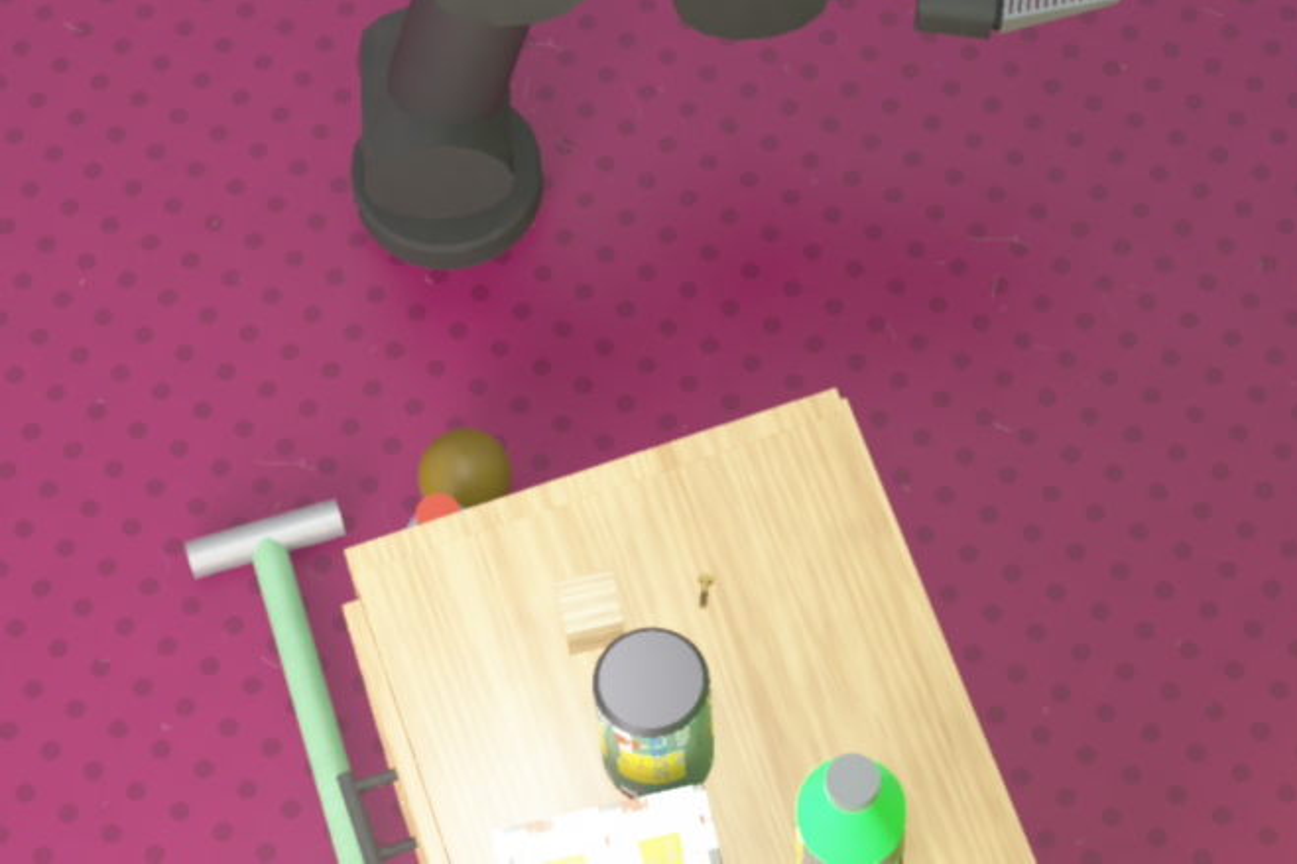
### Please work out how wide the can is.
0.2 feet.

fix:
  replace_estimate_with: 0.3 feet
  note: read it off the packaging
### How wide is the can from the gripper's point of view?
0.3 feet.

